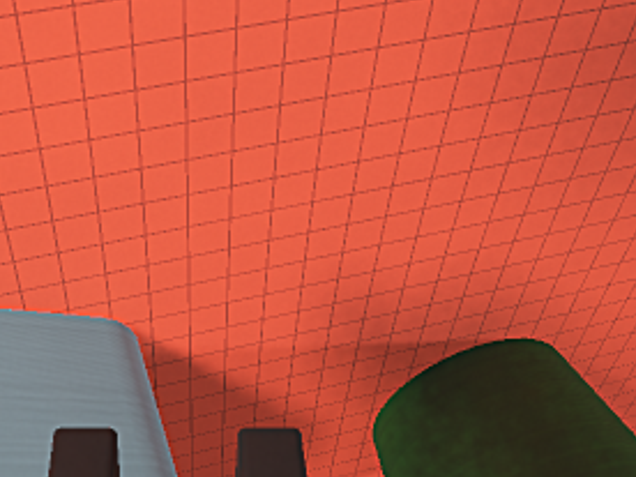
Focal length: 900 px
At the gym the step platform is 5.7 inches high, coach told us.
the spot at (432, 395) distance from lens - 10.4 inches
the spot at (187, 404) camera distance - 9.5 inches
